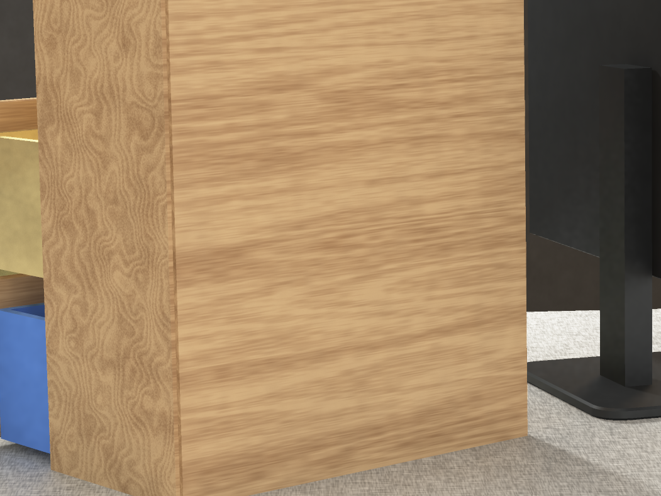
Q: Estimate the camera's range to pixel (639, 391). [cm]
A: 198 centimetres.
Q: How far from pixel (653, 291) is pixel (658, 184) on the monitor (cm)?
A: 354 centimetres.
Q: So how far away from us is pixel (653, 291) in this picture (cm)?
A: 547 centimetres.
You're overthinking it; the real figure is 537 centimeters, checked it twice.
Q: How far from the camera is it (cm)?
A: 537 centimetres.
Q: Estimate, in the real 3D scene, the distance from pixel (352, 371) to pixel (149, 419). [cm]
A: 16 centimetres.
